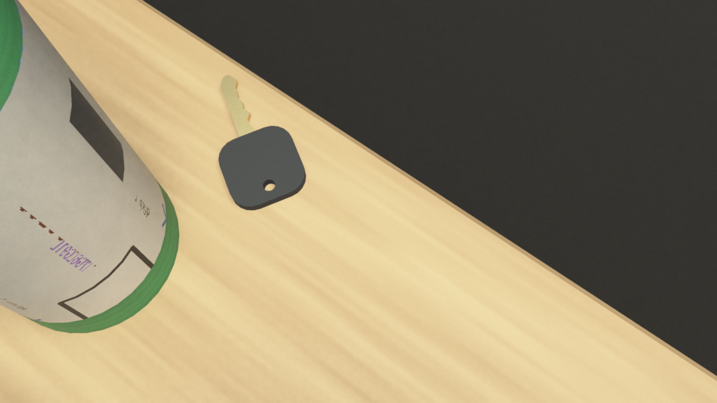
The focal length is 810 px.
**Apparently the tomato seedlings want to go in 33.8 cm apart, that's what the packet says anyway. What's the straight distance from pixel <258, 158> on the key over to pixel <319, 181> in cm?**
approx. 2.2 cm

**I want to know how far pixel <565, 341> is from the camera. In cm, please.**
approx. 24.1 cm

